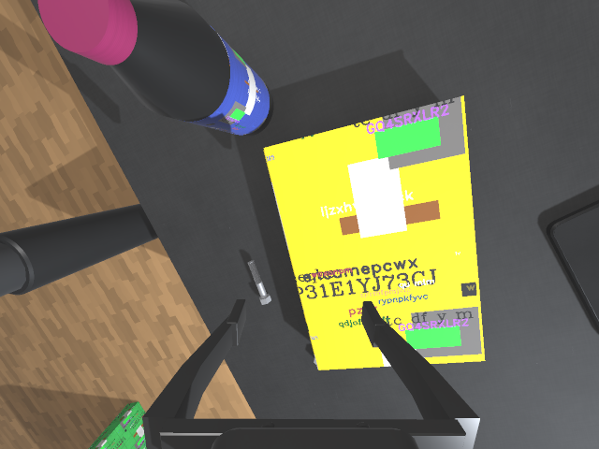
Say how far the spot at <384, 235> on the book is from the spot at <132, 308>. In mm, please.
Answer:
Approx. 1594 mm.
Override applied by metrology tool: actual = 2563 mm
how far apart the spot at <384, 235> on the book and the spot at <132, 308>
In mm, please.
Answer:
2563 mm.
